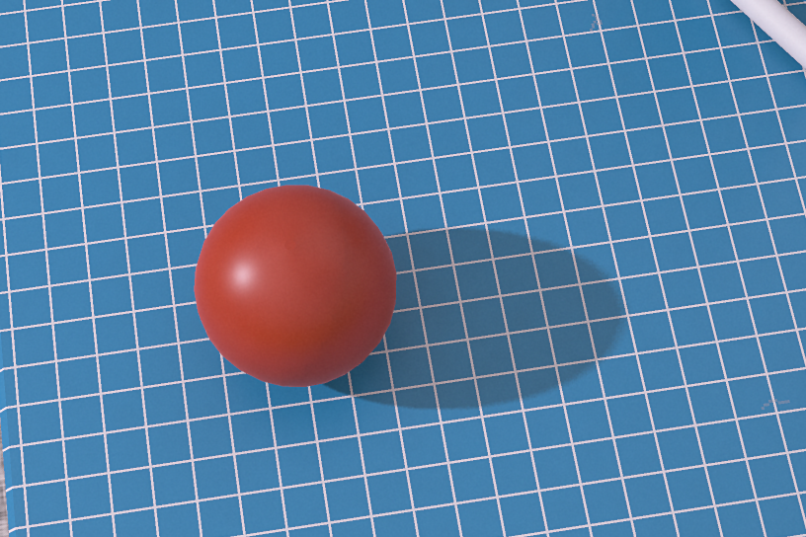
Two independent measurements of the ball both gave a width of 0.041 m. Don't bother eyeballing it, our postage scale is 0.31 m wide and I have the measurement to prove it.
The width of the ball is 0.041 m.
